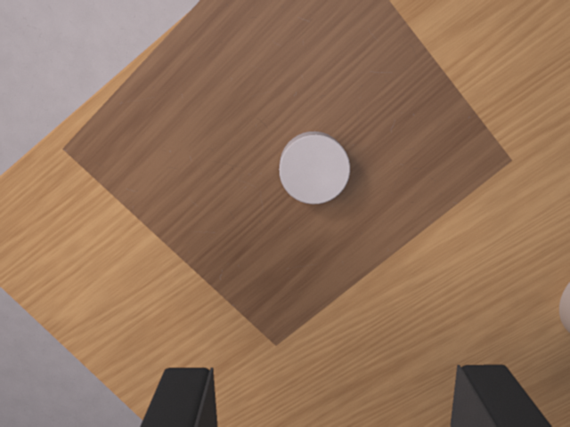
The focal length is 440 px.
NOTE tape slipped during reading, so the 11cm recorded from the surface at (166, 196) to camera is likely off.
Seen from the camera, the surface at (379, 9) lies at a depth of 33.2cm.
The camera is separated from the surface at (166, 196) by 38.1cm.
